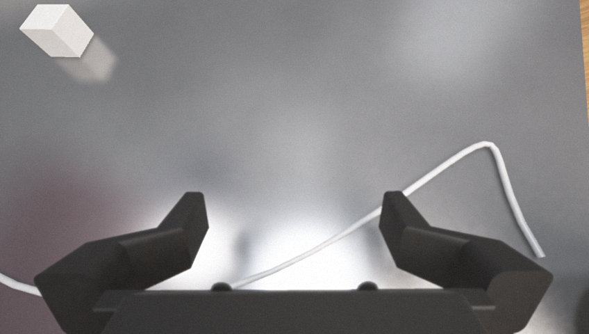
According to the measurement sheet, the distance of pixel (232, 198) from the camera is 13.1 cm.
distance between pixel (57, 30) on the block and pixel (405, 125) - 21.3 cm.
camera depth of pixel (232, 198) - 13.1 cm.
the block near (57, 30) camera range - 16.7 cm.
